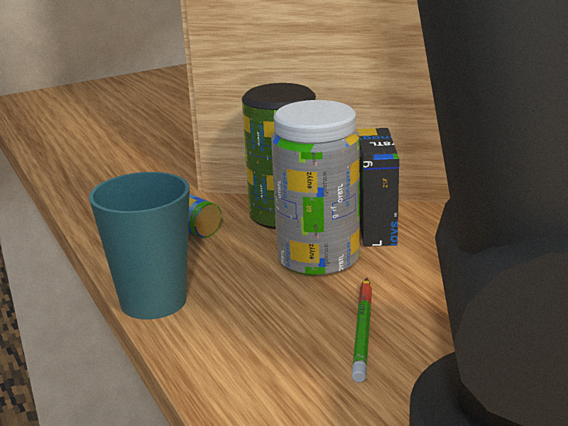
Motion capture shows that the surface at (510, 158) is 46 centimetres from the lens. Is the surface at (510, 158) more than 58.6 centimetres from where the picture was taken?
No.
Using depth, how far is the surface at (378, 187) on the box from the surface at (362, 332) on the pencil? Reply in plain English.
Measured in 3D, the distance from the surface at (378, 187) on the box to the surface at (362, 332) on the pencil is 19.1 centimetres.
